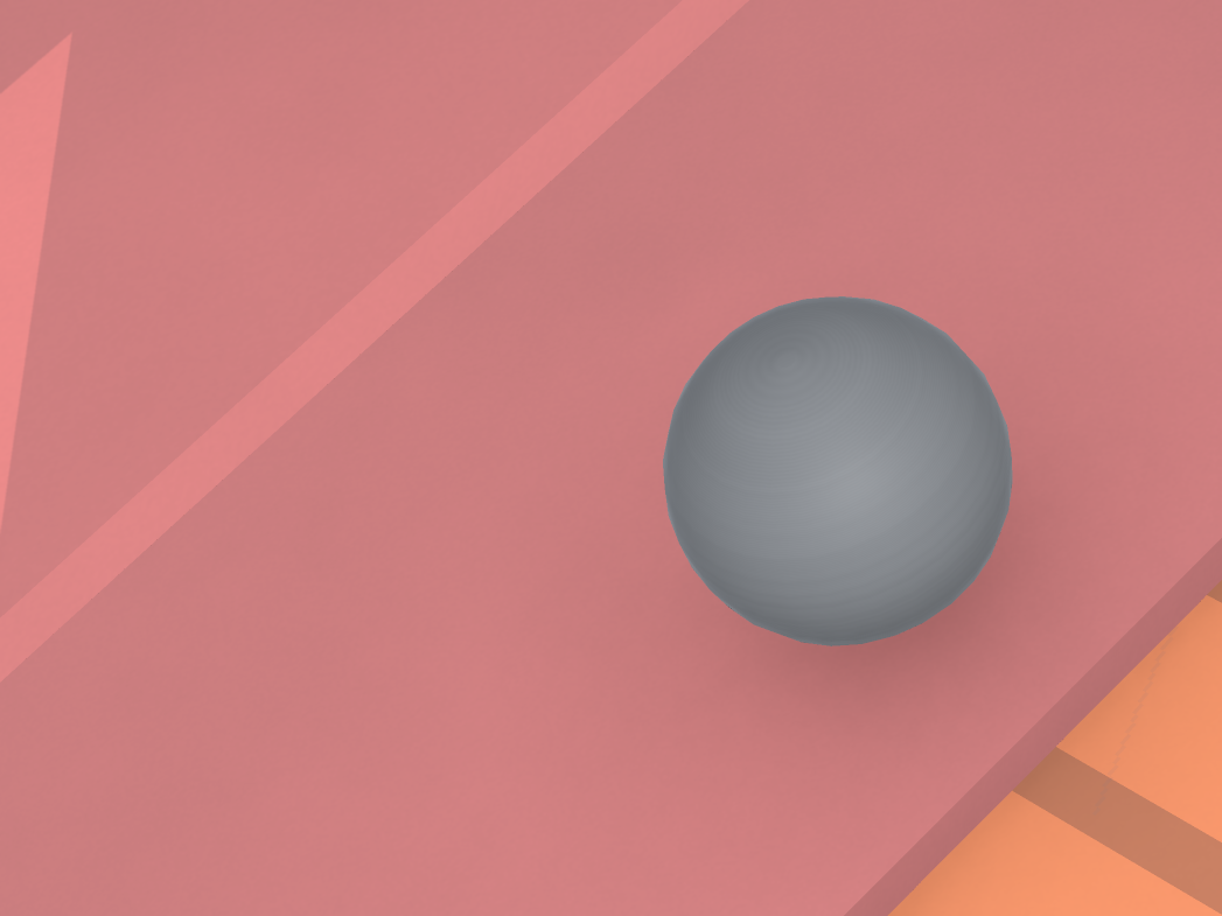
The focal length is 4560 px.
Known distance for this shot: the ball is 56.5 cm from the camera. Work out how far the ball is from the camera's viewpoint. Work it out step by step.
Distance ≈ 56.5 cm (your figure)
No estimate is needed, so the answer is 56.5 cm.
